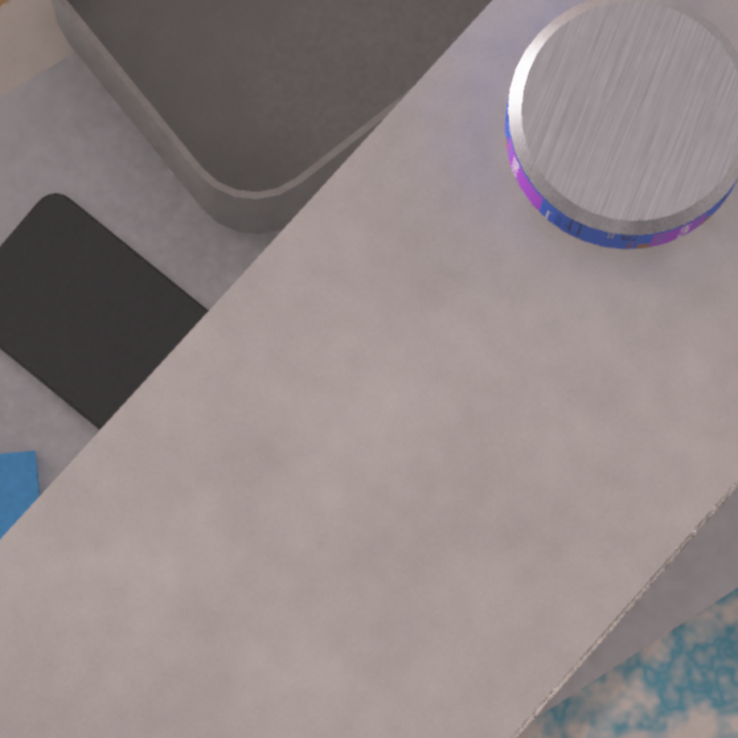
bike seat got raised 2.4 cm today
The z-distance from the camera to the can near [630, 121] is 133 cm.
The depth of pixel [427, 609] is 134 cm.
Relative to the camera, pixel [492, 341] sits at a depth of 136 cm.
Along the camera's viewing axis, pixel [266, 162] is 189 cm out.
